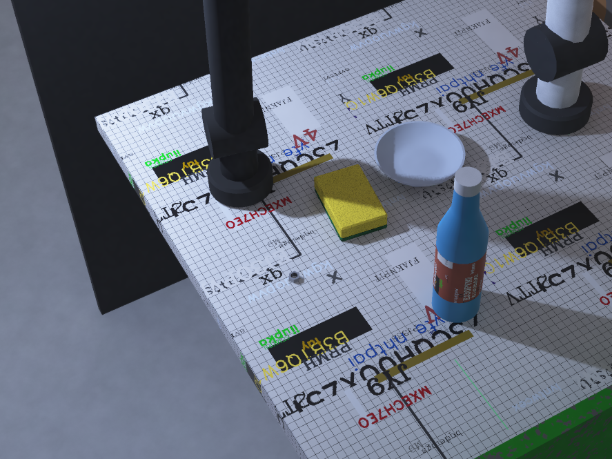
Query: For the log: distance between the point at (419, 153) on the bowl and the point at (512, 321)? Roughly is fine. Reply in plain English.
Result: About 0.3 meters apart.
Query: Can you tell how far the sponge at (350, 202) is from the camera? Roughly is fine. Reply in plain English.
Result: The depth is 1.5 meters.
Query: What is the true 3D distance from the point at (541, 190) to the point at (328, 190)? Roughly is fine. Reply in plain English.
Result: I'd say 0.3 meters.
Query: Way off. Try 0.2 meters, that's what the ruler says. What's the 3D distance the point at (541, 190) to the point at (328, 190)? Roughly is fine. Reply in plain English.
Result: 0.2 meters
